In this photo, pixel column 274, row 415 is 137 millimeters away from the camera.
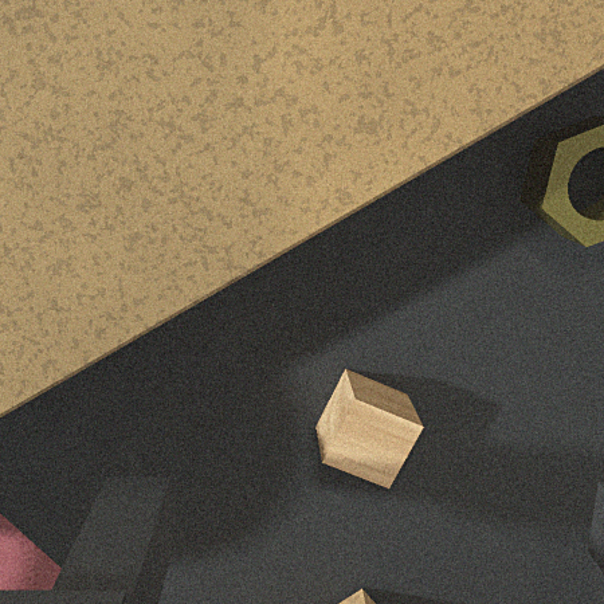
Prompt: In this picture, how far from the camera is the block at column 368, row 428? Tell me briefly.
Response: 123 millimeters from the camera.

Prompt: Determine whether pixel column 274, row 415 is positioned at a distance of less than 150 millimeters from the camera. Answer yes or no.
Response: yes

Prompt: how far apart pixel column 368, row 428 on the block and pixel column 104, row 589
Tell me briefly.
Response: 57 millimeters

